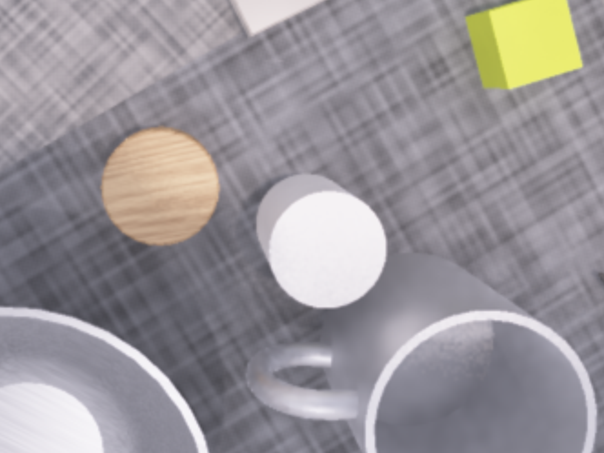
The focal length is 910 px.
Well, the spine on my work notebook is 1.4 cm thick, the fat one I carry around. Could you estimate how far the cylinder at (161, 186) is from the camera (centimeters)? 36.4 cm.
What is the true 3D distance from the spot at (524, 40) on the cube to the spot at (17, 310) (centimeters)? 22.1 cm.
